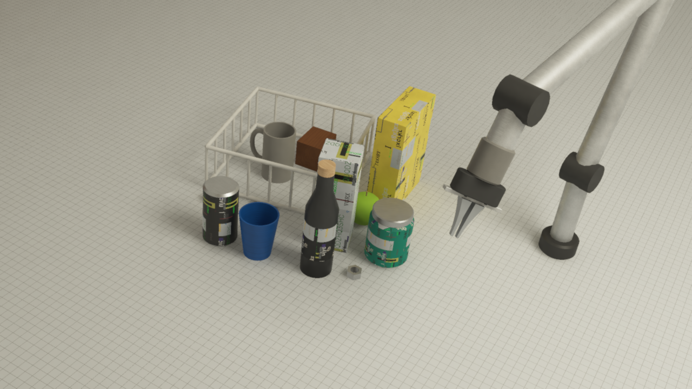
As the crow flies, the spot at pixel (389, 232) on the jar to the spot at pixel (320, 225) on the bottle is 14 centimeters.
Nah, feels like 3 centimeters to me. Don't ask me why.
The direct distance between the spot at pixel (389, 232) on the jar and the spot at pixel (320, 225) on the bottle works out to 14 centimeters.
